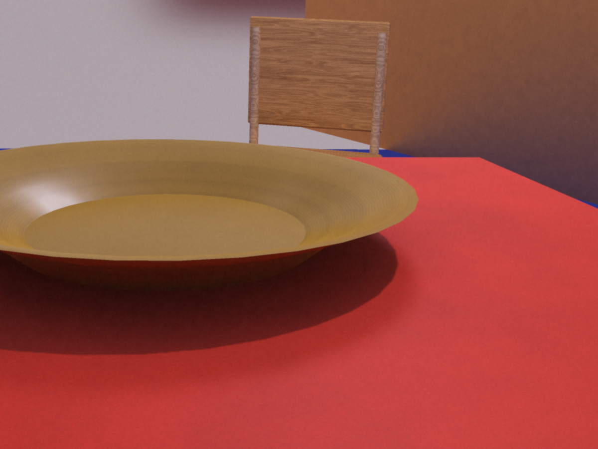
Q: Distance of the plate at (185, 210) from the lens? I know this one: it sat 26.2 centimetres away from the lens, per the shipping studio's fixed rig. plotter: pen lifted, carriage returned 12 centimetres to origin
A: 26.2 centimetres.
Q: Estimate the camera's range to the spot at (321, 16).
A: 544.6 centimetres.
